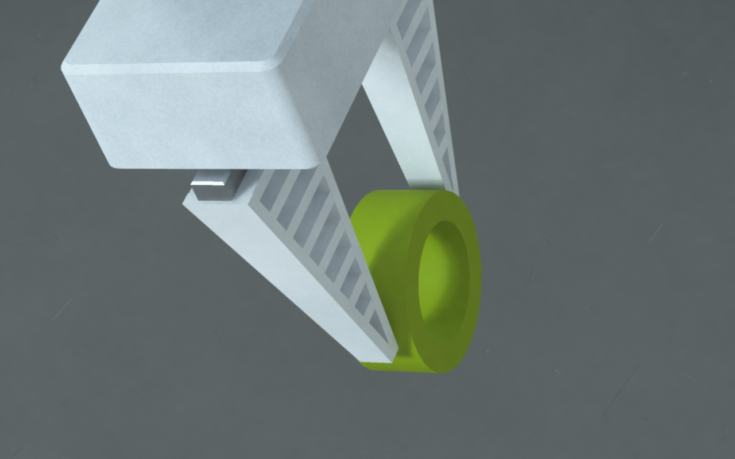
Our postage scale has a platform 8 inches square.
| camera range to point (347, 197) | 37.3 inches. |
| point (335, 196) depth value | 24.1 inches. |
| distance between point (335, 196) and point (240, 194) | 1.7 inches. |
